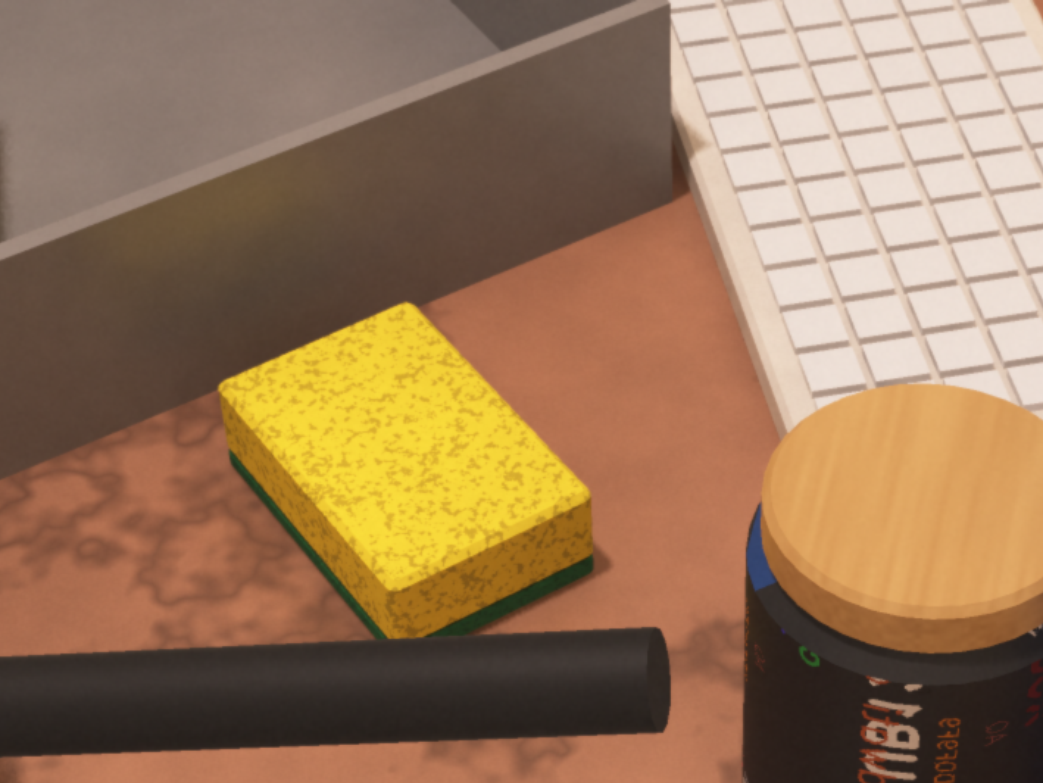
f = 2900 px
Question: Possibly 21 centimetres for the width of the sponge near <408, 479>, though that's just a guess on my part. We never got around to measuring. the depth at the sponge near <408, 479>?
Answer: The sponge near <408, 479> sits 78.3 centimetres from the camera.

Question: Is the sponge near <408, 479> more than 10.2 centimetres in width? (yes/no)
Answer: No

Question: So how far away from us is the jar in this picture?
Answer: The jar is at a depth of 64.5 centimetres.

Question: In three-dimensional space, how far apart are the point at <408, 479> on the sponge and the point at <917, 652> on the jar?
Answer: A straight line from the point at <408, 479> on the sponge to the point at <917, 652> on the jar would be 19.1 centimetres long.

